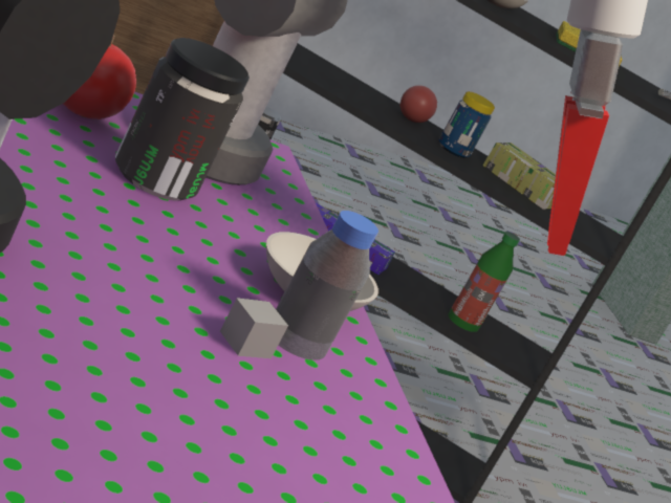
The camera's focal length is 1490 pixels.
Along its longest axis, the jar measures 12.7 centimetres.
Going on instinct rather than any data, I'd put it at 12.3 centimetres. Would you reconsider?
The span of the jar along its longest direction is 12.7 centimetres.
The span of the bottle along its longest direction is 11 centimetres.
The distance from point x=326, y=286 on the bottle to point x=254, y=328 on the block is 6.2 centimetres.
